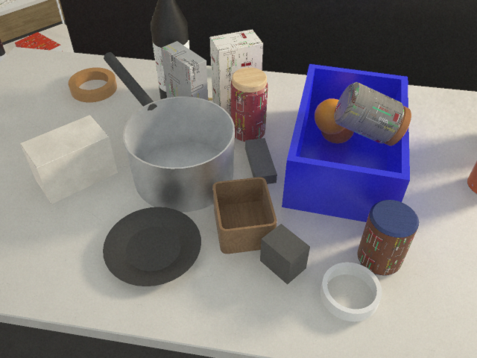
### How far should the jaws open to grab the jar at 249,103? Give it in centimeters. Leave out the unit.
6.9

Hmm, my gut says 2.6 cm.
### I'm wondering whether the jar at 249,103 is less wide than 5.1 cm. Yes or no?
No

